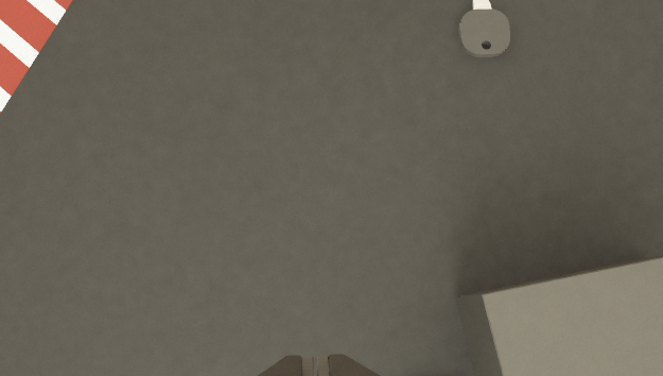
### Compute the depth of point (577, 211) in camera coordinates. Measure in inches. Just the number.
9.8

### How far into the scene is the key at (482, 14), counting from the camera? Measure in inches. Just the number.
10.4

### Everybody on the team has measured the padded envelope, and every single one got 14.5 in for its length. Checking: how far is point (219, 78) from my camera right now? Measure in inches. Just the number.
10.1

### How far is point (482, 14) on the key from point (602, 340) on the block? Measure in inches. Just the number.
5.6

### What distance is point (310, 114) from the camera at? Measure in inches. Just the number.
10.1

